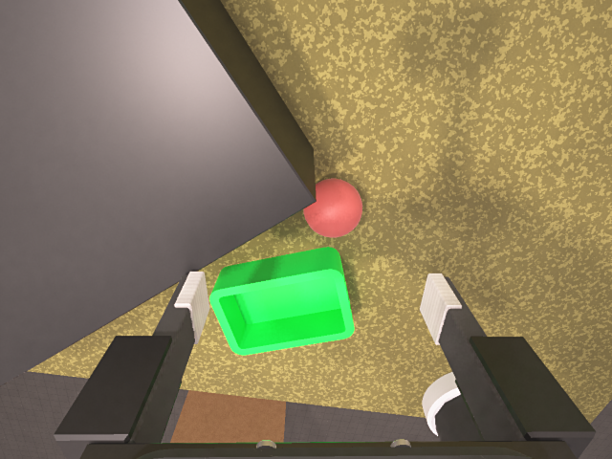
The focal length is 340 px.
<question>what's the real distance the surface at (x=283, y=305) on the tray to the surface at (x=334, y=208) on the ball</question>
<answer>117 mm</answer>
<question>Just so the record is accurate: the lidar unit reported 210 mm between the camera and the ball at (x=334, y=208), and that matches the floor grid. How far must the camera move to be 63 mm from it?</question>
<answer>147 mm</answer>
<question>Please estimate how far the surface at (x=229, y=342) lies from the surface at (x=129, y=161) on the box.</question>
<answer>178 mm</answer>
